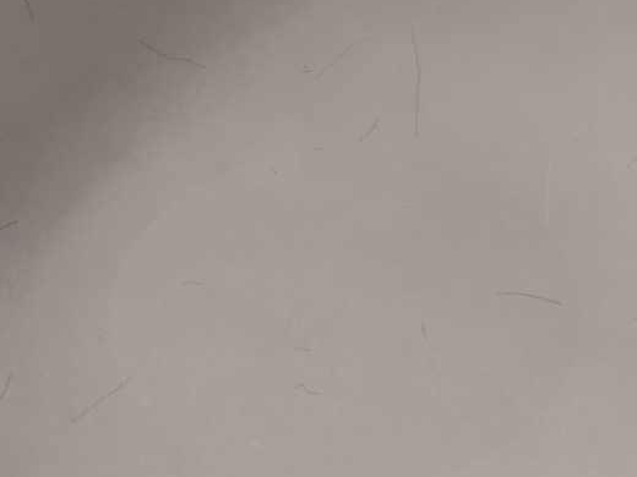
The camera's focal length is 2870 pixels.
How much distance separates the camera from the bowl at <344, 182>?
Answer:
About 41.8 cm
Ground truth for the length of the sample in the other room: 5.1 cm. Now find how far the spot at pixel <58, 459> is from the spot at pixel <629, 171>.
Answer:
About 9.5 cm
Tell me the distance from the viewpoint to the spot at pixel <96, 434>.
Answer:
About 38.4 cm
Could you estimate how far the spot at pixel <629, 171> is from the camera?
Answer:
About 41.5 cm
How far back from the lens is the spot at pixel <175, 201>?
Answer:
About 41.6 cm
